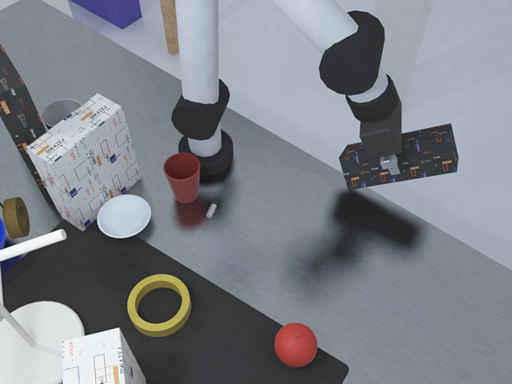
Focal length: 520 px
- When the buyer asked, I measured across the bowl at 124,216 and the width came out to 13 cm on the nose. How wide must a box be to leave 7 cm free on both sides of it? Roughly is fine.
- 27 cm.
